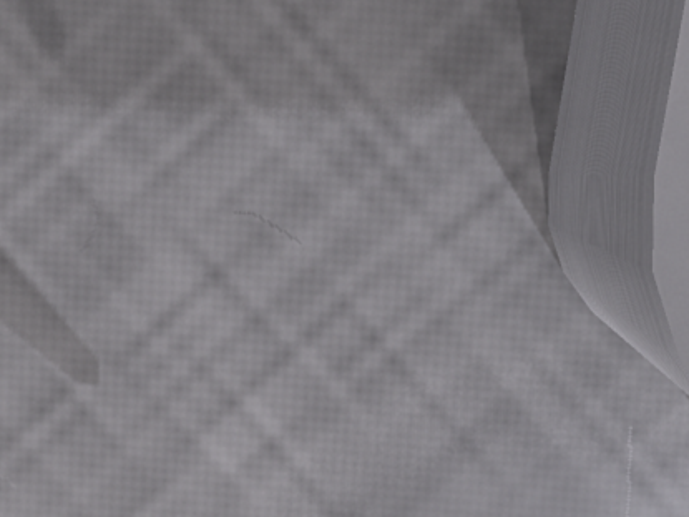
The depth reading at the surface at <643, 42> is 0.101 m.
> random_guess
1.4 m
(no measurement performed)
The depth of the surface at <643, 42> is 0.101 m.
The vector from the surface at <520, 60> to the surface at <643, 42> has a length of 0.064 m.
